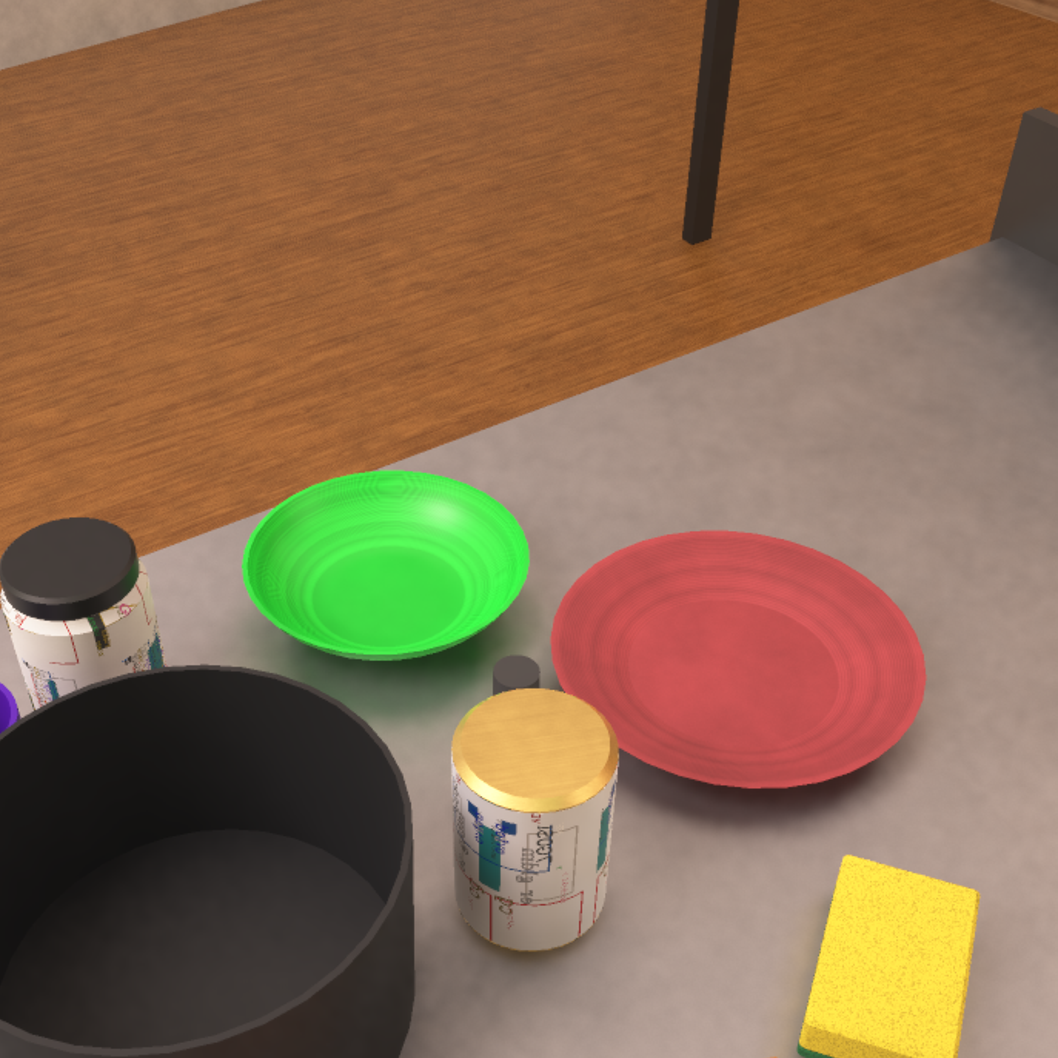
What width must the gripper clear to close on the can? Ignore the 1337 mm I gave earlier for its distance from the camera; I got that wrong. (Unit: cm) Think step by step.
Depth ≈ 62.7 cm
Opposite edges: (453, 820), (612, 820)
Span in pixels = 612 - 453 = 159 px
Focal length ≈ 1420 px
Real span = depth * span in pixels / focal length = 62.7 * 159 / 1420 = 7.0 cm
